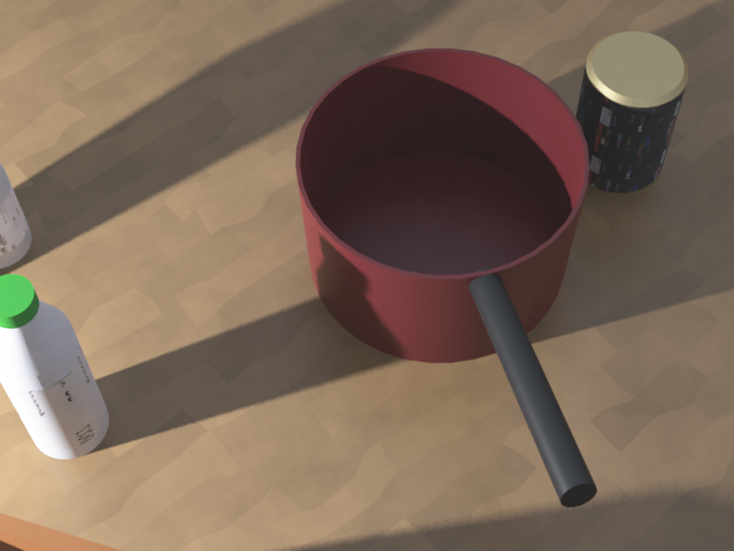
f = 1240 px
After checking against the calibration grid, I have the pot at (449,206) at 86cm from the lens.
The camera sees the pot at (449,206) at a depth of 86cm.
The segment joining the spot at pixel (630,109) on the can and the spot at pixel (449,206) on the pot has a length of 14cm.
